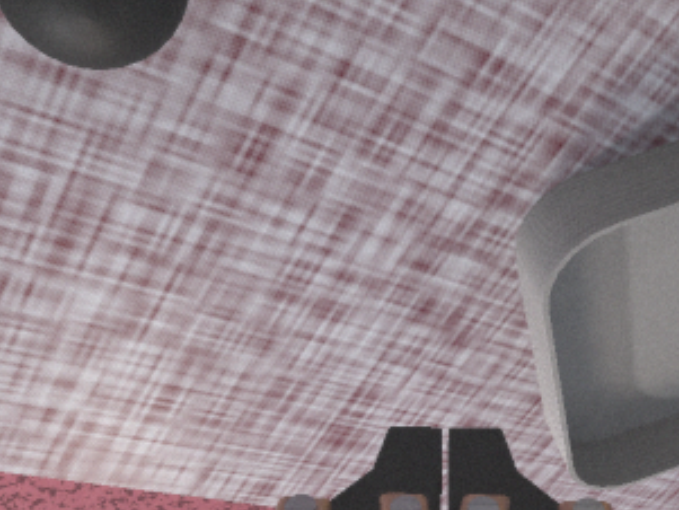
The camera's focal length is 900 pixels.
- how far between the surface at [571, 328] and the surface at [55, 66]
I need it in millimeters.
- 196 mm.
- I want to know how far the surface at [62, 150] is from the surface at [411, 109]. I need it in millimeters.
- 94 mm.
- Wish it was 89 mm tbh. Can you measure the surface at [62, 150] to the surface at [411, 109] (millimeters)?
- 94 mm.
